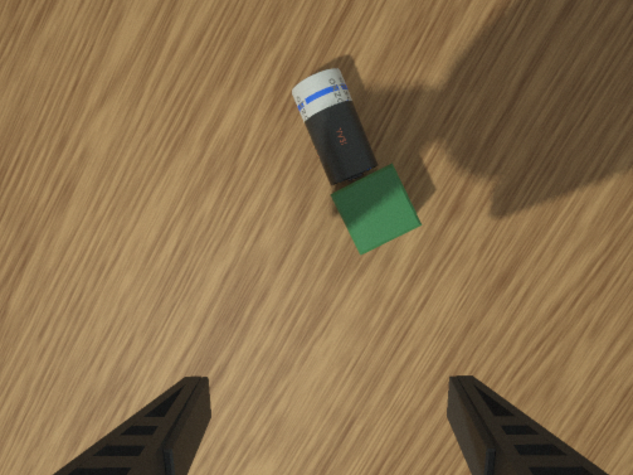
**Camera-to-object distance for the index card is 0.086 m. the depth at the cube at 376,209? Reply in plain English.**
The distance from the camera to the cube at 376,209 is 0.185 m.

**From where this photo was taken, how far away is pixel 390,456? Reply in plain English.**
Pixel 390,456 has a depth from the camera of 0.232 m.

